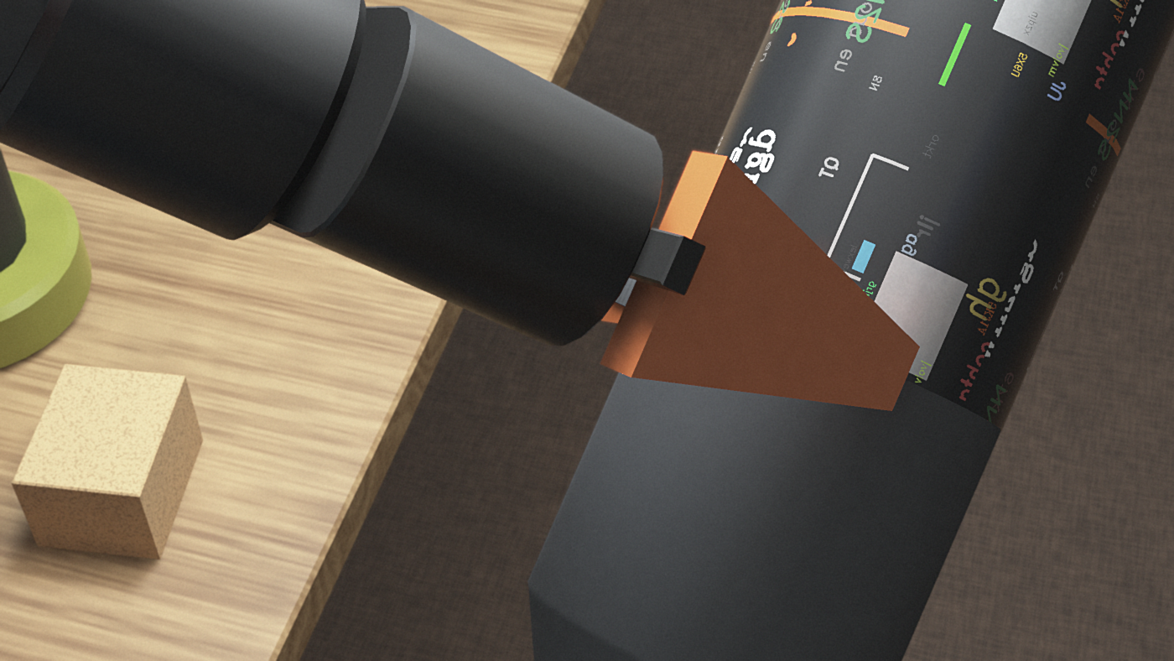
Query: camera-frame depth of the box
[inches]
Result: Roughly 26.7 inches from the viewpoint.
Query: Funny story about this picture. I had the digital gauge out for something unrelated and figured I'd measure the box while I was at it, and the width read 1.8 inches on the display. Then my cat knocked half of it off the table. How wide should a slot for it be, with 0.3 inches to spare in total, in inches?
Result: That comes to 2.1 inches.
